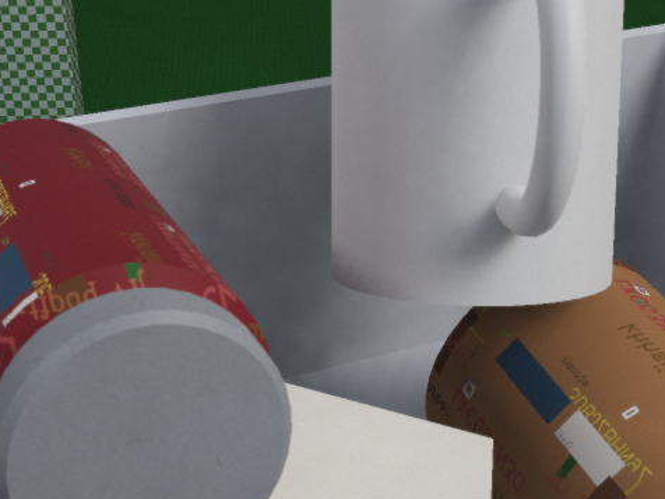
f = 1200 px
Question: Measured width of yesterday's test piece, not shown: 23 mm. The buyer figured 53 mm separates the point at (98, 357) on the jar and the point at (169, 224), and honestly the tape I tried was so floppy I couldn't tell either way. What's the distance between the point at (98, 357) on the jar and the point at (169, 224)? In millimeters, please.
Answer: 65 mm

